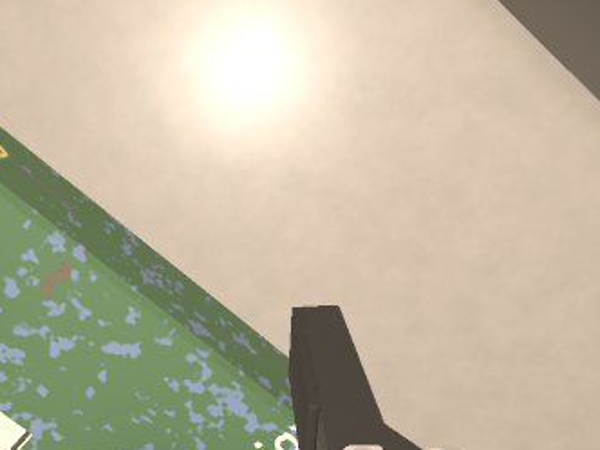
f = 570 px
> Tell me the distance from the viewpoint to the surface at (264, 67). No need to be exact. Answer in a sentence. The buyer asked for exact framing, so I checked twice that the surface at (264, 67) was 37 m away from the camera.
About 37 inches, going by the photo. Is 37 m a typo?
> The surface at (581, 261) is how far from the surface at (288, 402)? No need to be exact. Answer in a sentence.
My estimate is 39 inches.
